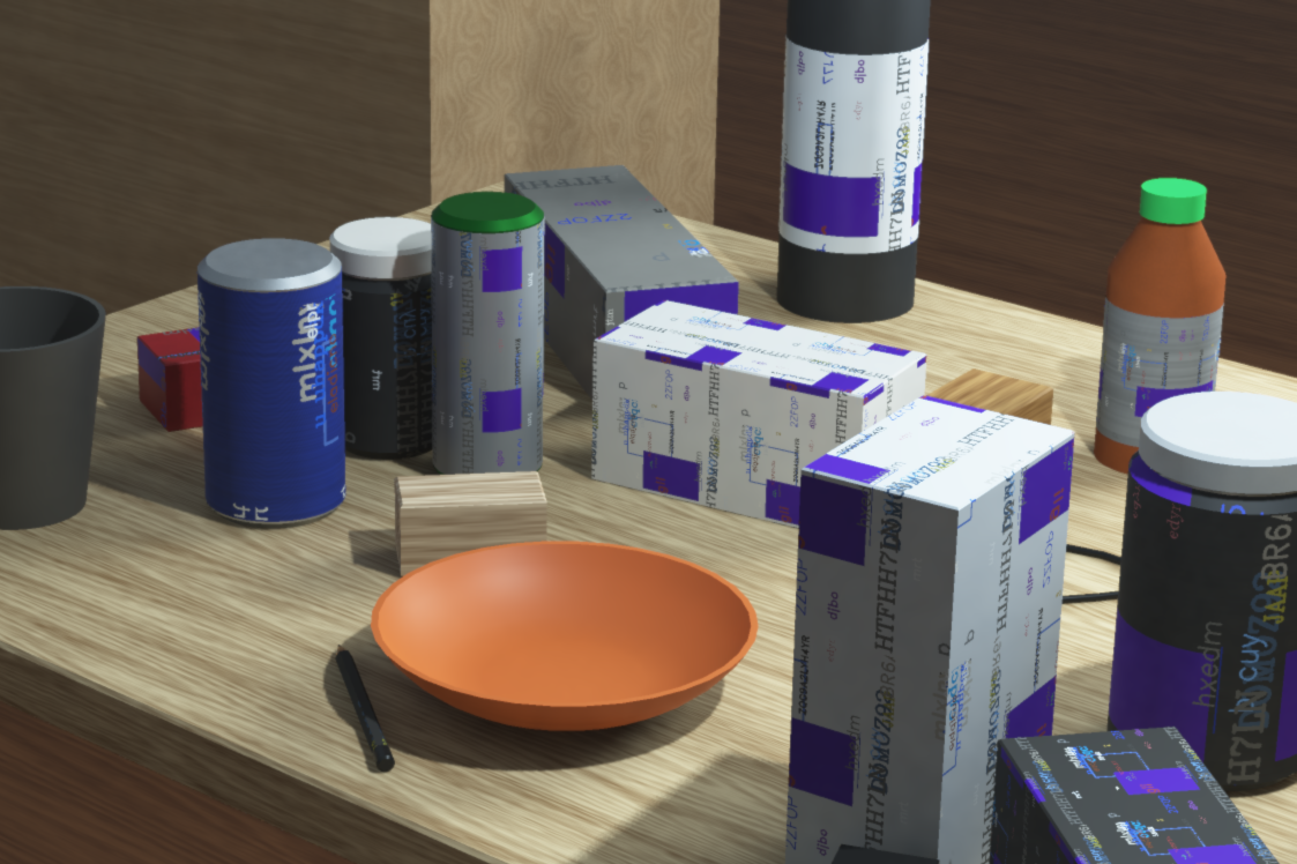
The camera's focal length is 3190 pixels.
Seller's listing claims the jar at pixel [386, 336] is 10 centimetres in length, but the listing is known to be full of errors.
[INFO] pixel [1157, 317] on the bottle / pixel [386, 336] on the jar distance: 37 centimetres.
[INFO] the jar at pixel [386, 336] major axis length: 12 centimetres.
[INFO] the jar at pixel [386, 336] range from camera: 153 centimetres.
